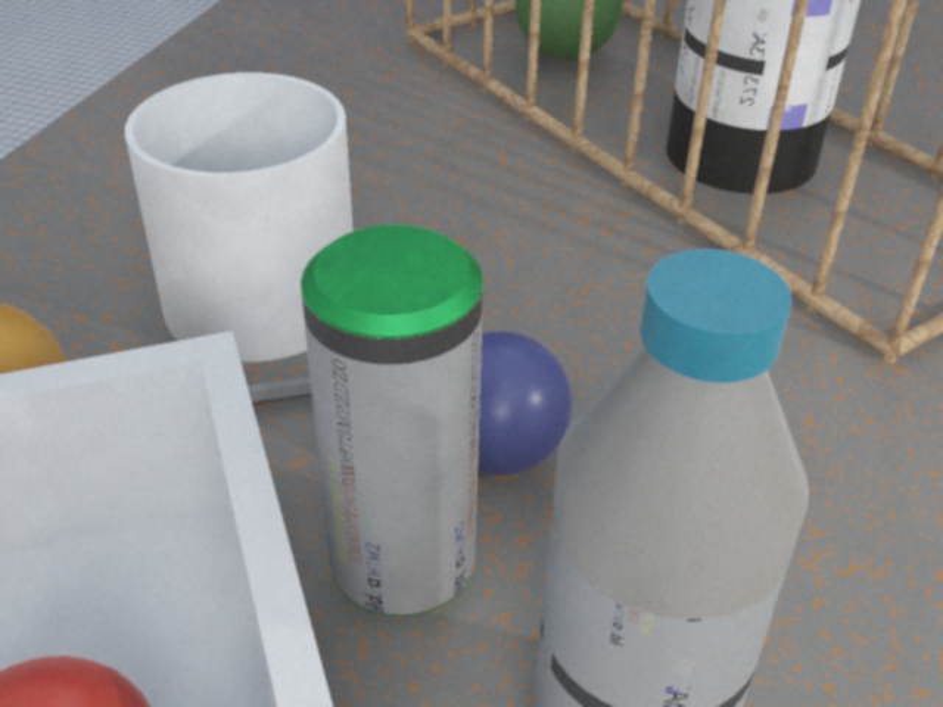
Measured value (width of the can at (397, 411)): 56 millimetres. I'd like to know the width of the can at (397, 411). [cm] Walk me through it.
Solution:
True size = 5.6 cm, as given
So the width is 5.6 cm.
